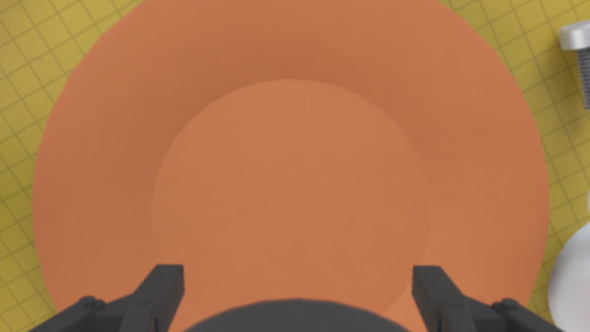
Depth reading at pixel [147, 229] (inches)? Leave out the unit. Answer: 9.2
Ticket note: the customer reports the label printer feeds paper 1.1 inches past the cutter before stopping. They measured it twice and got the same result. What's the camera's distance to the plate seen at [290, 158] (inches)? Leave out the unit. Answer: 9
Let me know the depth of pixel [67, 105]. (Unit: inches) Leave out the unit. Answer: 8.3
